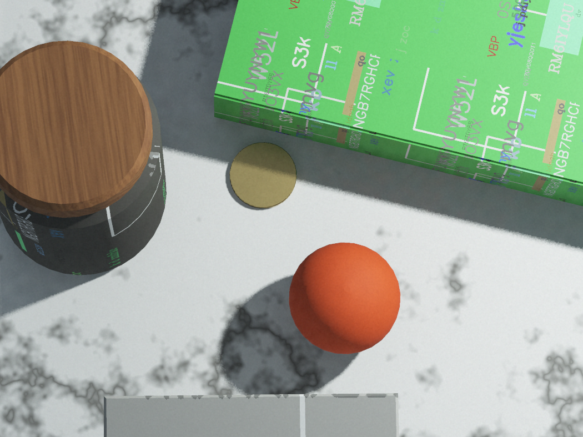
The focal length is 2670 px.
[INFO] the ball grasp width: 39 mm
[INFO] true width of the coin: 24 mm
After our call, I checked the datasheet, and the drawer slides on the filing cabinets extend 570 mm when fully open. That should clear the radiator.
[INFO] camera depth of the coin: 981 mm
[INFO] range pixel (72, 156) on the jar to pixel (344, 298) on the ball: 124 mm
